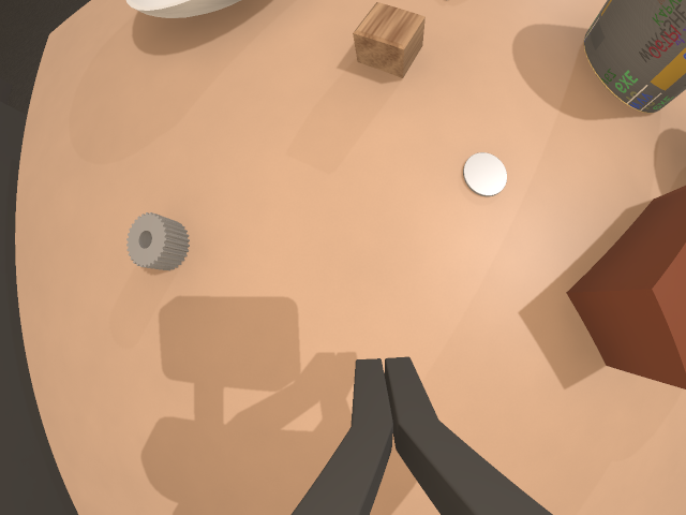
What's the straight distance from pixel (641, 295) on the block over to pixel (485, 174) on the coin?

3.4 in.

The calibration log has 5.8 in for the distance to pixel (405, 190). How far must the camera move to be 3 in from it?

2.8 in.

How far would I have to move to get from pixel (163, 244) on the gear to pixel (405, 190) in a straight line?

4.4 in.

